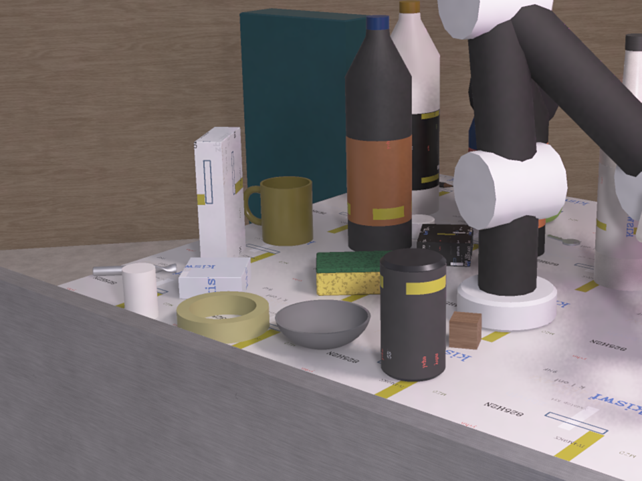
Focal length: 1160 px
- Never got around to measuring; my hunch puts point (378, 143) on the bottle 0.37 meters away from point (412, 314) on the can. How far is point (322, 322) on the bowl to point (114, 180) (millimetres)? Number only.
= 3482
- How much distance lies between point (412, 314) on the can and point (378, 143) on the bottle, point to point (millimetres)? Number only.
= 424
